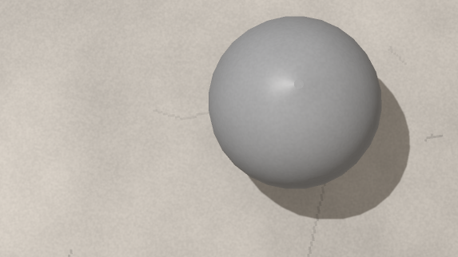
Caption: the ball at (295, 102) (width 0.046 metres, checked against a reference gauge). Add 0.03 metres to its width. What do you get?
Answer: 0.076 metres
